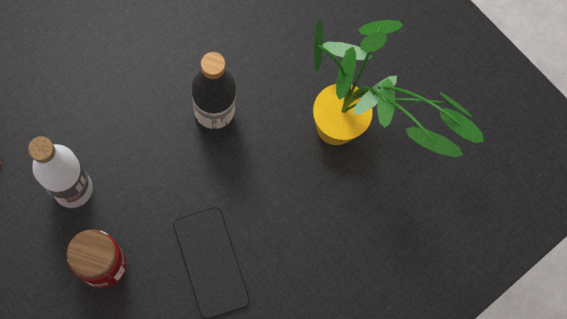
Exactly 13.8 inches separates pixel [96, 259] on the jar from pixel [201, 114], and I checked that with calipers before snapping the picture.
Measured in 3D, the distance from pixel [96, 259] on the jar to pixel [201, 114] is 13.8 inches.
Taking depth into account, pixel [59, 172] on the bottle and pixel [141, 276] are 12.2 inches apart.
